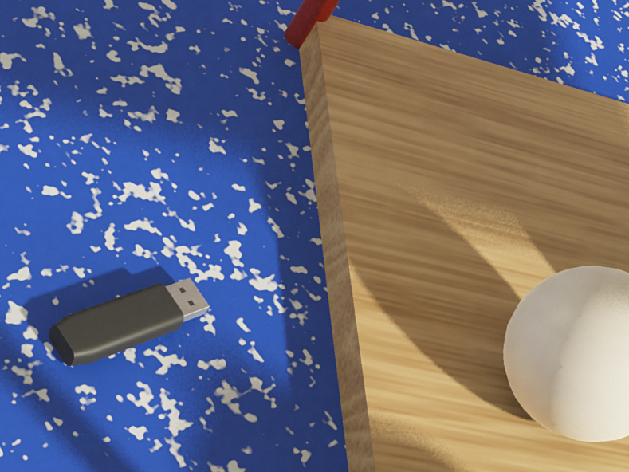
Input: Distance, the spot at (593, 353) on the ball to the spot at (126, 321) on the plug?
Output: 0.143 m
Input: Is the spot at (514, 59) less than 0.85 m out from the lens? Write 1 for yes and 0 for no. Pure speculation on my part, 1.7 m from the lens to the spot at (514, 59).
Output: 1
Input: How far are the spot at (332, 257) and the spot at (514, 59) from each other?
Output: 0.179 m
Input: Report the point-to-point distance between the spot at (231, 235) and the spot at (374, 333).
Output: 0.061 m
